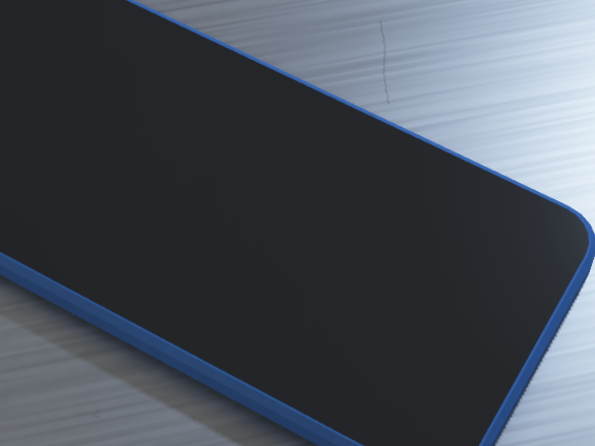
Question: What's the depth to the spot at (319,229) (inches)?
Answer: 13.2 inches from the camera.

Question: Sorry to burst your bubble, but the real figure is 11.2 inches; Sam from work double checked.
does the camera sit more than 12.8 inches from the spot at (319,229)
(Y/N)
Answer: N

